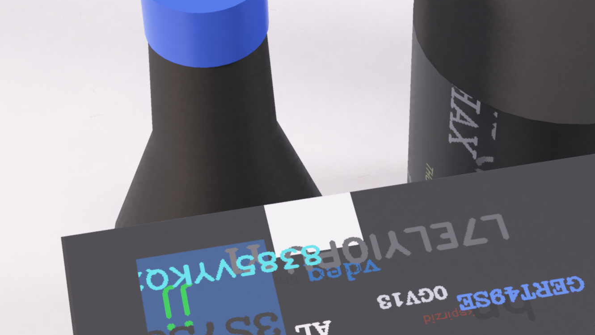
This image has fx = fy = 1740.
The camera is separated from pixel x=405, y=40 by 727mm.
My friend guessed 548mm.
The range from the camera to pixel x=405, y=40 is 727mm.
